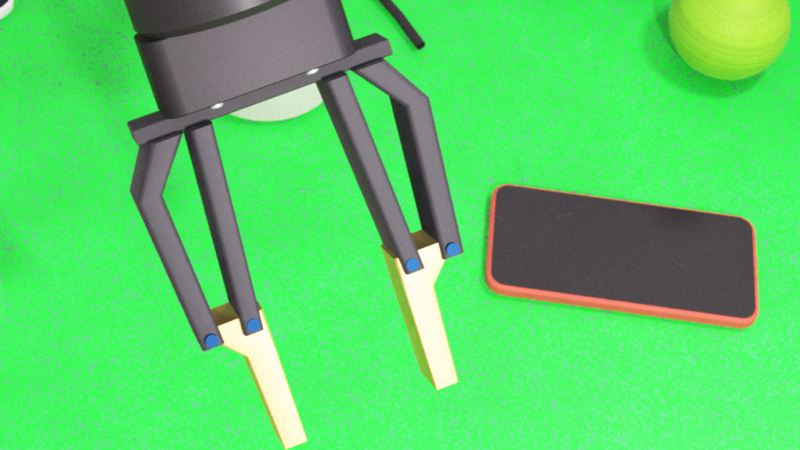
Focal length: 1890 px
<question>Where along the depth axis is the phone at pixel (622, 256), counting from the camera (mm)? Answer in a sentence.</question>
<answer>The phone at pixel (622, 256) has a depth from the camera of 992 mm.</answer>
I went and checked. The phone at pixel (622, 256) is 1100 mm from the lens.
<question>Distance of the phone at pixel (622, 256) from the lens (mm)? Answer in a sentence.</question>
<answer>The z-distance from the camera to the phone at pixel (622, 256) is 1100 mm.</answer>
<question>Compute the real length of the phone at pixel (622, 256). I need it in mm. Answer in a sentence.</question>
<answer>Along its longest axis, the phone at pixel (622, 256) measures 158 mm.</answer>
